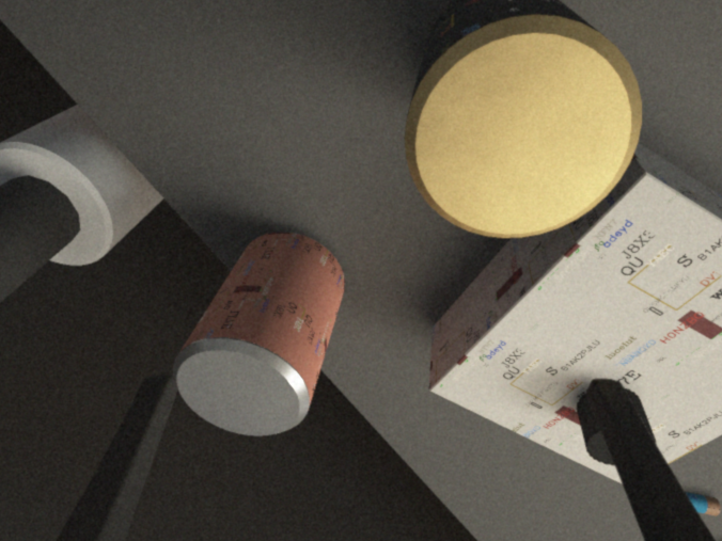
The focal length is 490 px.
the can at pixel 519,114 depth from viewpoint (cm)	15.2
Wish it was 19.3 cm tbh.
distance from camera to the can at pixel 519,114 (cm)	15.2
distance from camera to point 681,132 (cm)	25.1
